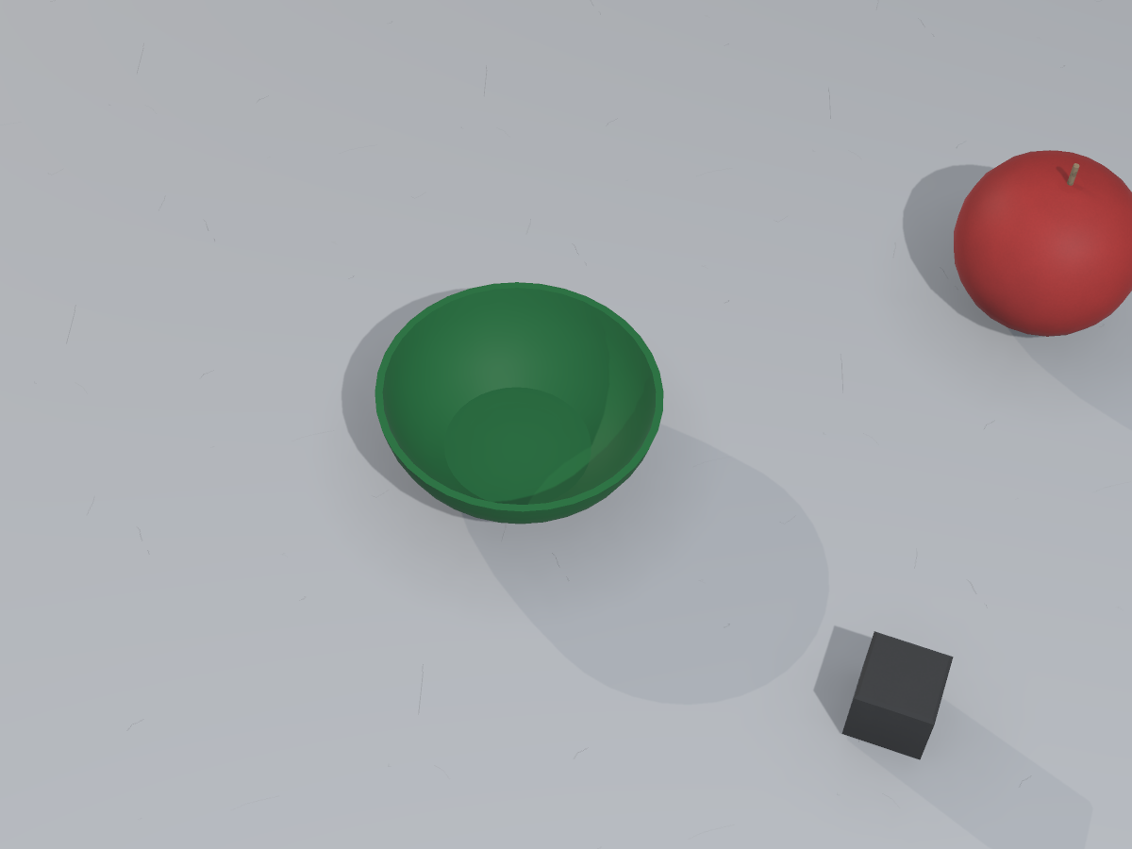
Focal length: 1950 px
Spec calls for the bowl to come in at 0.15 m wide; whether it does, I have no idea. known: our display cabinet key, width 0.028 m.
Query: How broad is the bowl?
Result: 0.111 m
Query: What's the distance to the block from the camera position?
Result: 0.692 m
